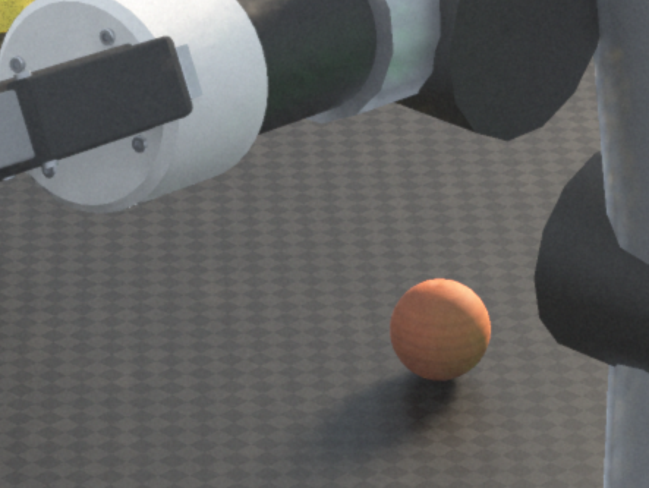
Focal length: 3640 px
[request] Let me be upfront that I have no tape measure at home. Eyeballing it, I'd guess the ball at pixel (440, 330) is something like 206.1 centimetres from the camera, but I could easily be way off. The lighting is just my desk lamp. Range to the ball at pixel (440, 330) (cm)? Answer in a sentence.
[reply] It's about 152.6 centimetres away.
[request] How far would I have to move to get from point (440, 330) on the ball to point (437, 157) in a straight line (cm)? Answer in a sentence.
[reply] The distance is about 25 centimetres.
